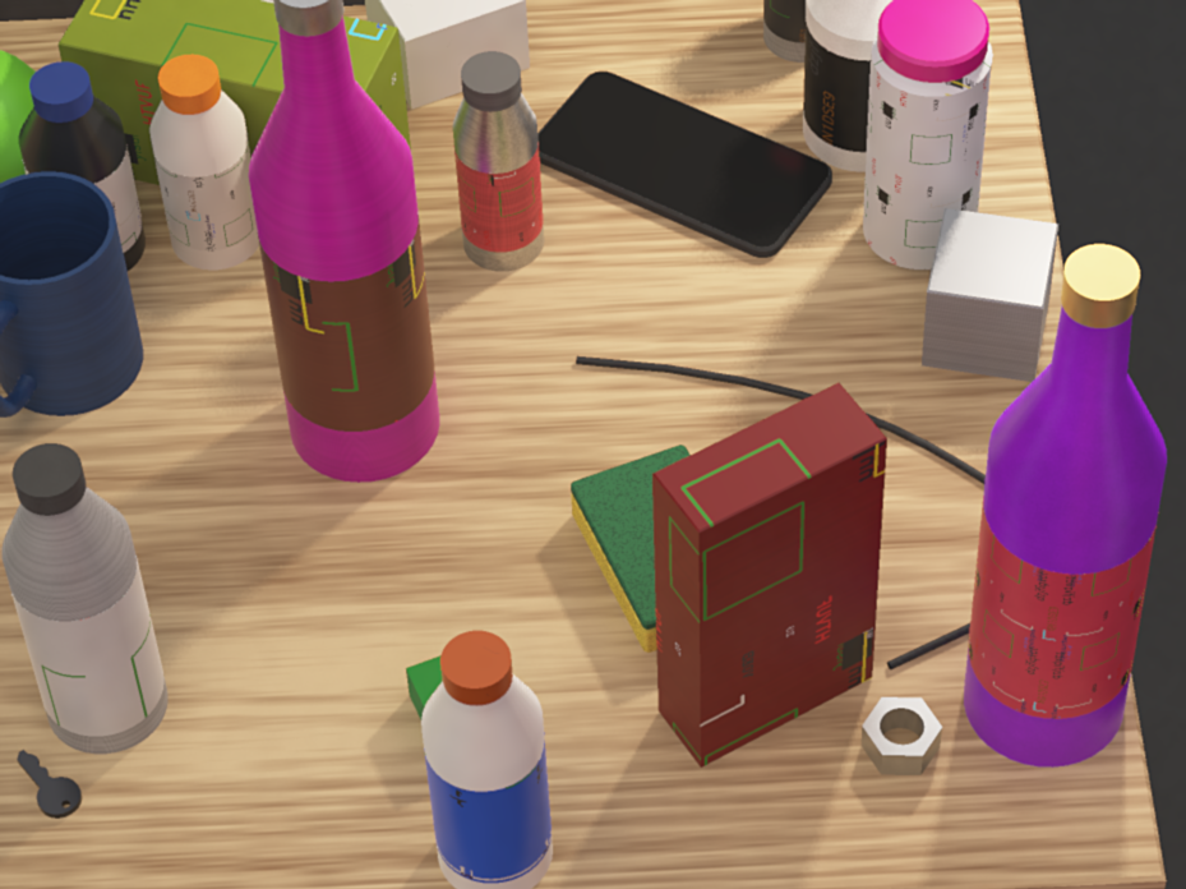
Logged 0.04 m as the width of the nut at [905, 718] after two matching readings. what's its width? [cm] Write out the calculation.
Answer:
Actual size ~ 4.0 cm (given)
Answer: 4.0 cm
